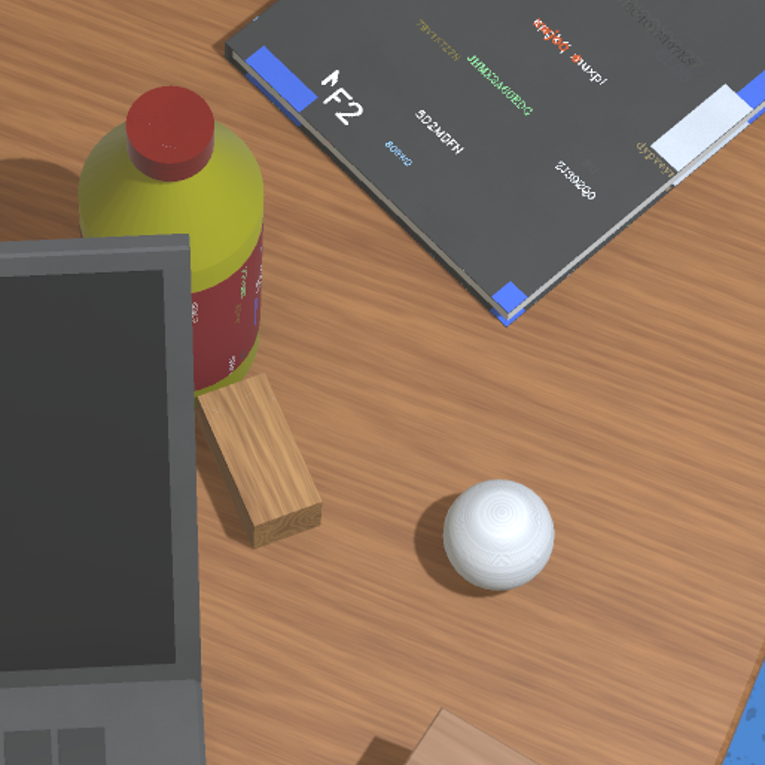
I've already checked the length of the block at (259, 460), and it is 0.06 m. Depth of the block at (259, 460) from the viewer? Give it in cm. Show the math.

Physical size = 6.0 cm (given)
Endpoints: (226, 385), (291, 534)
Size in the image = √((291 - 226)² + (534 - 385)²) = 163 px
Focal length ≈ 4250 px
Depth = focal length · physical size / size in the image = 4250 · 6.0 / 163 = 156.4 cm
